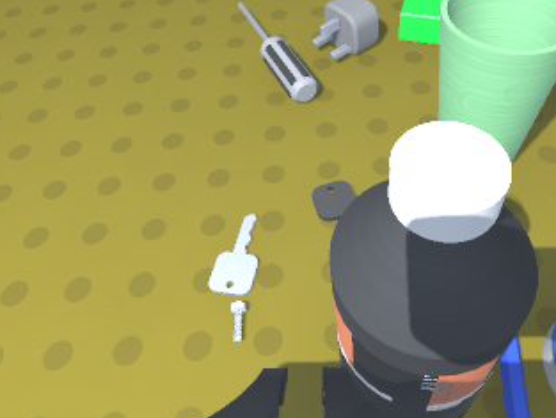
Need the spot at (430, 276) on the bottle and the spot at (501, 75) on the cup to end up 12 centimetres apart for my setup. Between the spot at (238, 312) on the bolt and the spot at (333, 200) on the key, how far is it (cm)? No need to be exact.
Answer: 9 centimetres.
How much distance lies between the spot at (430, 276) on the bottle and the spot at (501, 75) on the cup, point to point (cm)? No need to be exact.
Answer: 13 centimetres.
